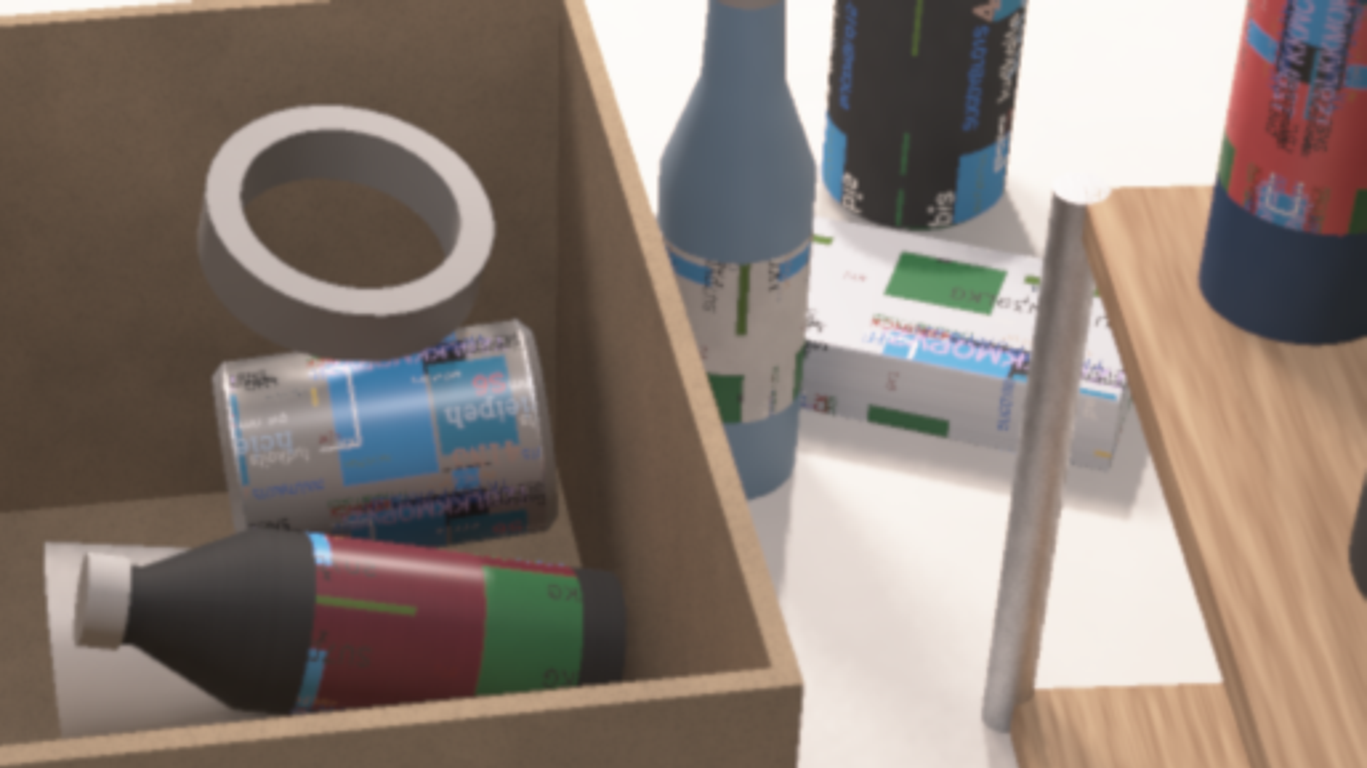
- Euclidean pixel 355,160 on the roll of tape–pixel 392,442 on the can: 4.5 inches
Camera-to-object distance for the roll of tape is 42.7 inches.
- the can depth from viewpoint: 40.8 inches
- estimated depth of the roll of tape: 42.7 inches
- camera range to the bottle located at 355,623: 38.5 inches
